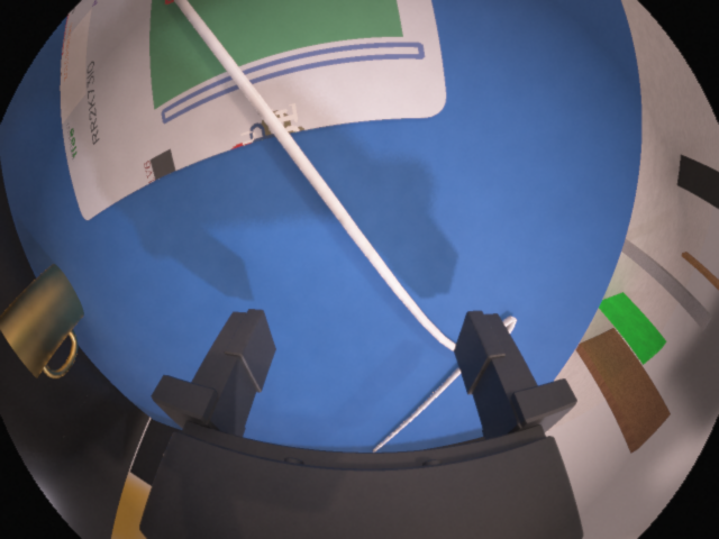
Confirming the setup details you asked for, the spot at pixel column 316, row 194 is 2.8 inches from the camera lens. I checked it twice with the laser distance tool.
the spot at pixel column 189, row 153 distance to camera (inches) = 2.4
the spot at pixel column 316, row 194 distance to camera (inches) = 2.8
